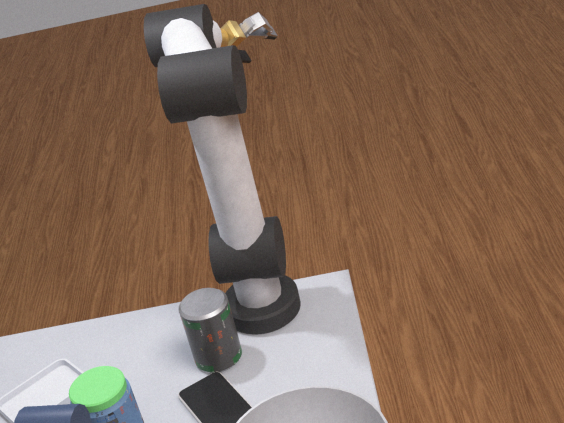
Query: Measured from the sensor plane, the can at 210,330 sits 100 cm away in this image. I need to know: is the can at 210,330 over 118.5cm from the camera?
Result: No
